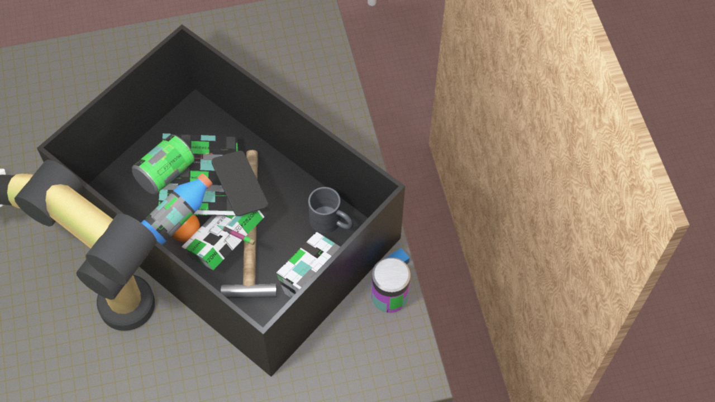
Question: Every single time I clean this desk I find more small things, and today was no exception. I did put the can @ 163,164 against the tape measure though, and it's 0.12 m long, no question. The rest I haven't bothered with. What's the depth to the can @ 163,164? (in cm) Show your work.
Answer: True span = 12.0 cm (given)
Edge pixels: (139, 184), (186, 144)
Span in pixels = sqrt((186 - 139)**2 + (184 - 144)**2) = 62 px
Focal length ~ 1090 px
Depth = focal length * true span / span in pixels = 1090 * 12.0 / 62 = 211.0 cm
